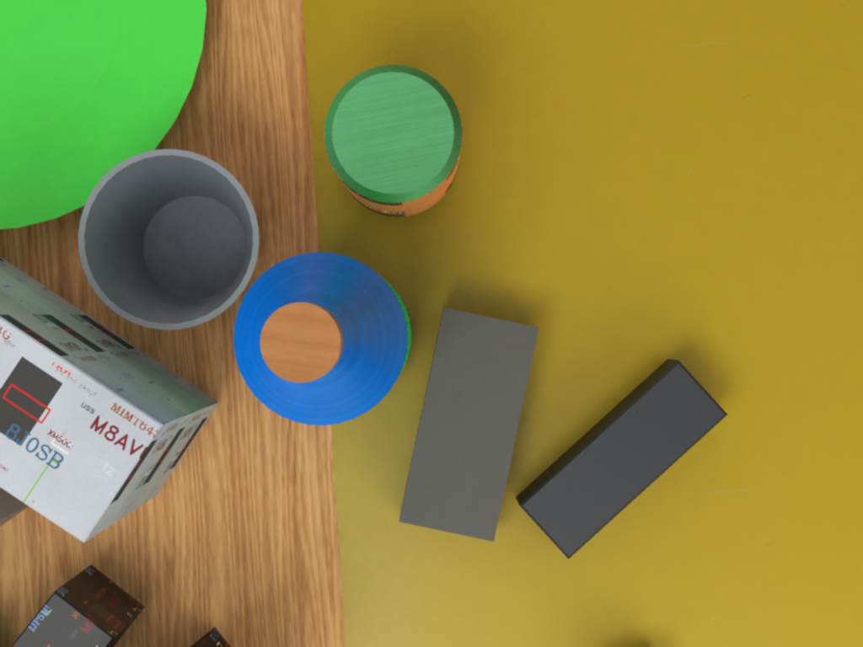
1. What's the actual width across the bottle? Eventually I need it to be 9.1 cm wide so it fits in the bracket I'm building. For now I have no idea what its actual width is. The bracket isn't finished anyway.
7.5 cm
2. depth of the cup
93.6 cm
